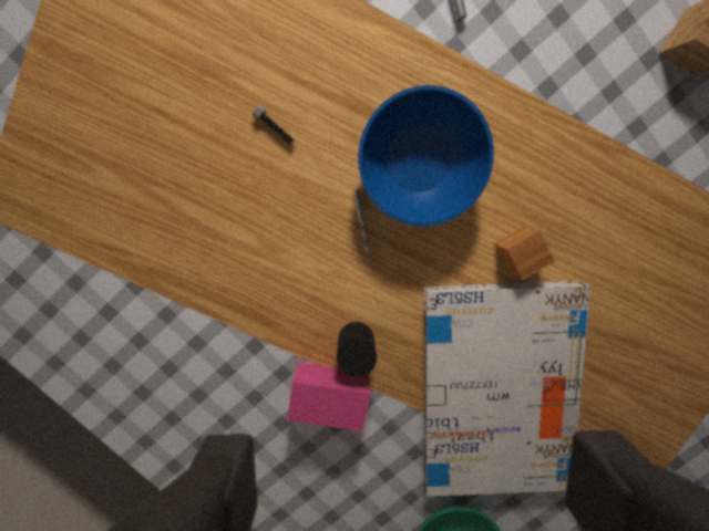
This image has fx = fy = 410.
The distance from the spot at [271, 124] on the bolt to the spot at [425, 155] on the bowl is 126 mm.
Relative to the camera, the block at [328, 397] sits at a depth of 345 mm.
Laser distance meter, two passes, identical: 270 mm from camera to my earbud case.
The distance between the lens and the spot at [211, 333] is 372 mm.
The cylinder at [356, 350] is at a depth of 334 mm.
